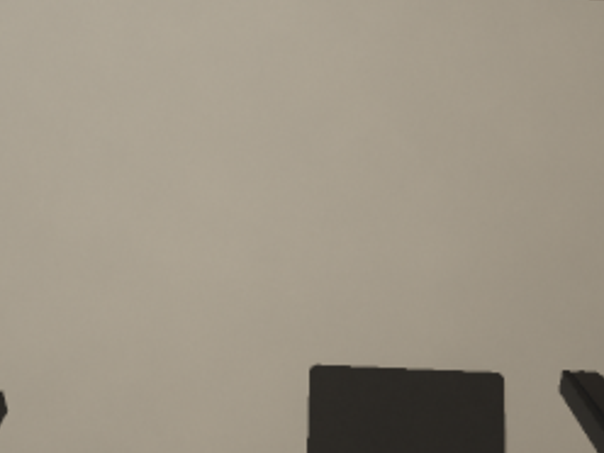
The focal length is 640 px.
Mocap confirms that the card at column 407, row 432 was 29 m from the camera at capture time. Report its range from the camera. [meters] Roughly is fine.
That 29 m doesn't fit this picture. I'd estimate 0.29 m.
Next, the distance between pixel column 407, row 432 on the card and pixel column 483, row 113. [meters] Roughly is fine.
0.15 m.
